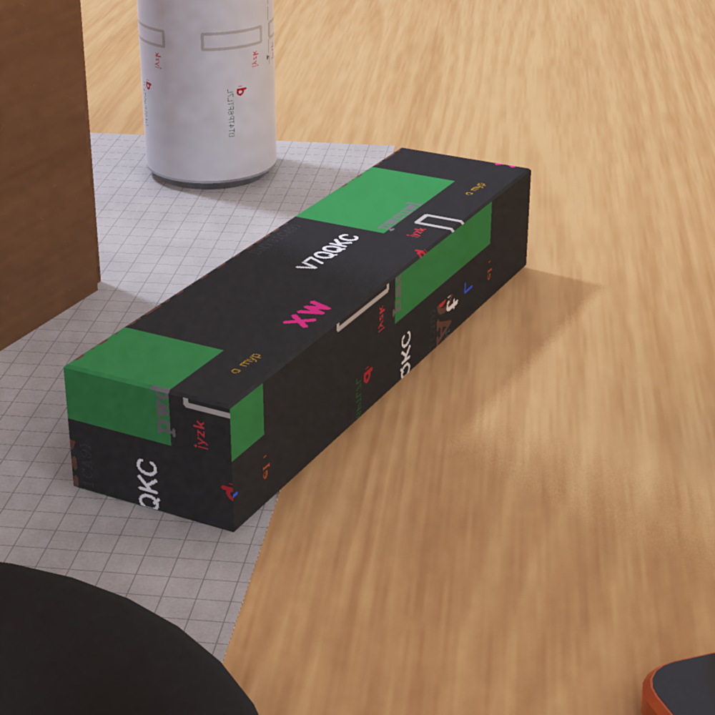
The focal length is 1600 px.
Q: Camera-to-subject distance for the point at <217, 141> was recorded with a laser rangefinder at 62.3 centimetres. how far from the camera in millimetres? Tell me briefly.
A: Using the given value, 623 millimeters.
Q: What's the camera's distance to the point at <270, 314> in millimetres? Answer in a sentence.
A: That's 438 millimeters.
